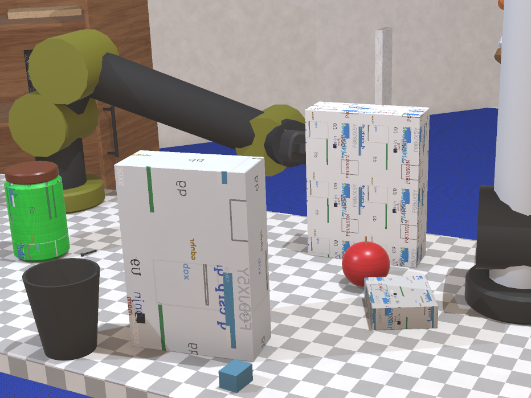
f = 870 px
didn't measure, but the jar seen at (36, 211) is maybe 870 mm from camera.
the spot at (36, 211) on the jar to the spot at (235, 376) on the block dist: 481 mm
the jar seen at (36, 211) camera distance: 1220 mm
